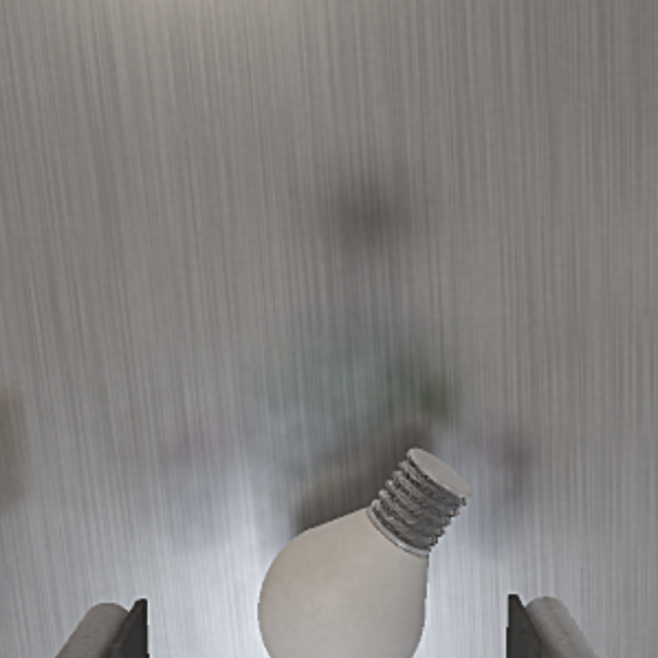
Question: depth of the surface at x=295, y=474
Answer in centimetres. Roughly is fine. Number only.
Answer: 19

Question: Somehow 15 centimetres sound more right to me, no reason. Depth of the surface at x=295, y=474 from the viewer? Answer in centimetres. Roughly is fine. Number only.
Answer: 19

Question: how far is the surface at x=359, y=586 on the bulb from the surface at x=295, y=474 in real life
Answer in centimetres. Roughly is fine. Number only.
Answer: 4

